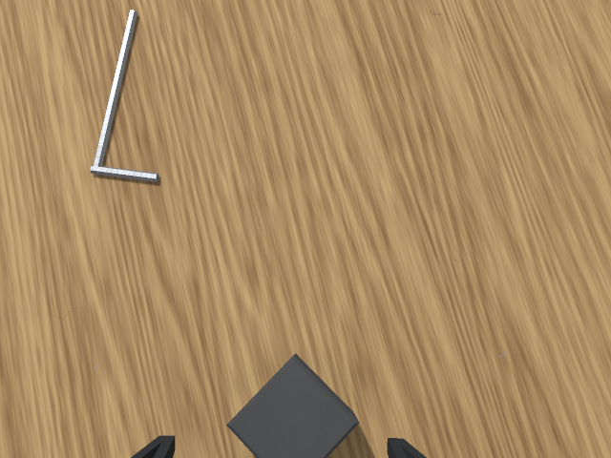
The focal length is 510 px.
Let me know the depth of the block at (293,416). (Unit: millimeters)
151 mm.
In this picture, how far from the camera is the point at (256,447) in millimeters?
149 mm.
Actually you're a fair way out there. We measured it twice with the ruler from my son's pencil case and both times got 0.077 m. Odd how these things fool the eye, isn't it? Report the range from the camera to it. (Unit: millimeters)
77 mm.
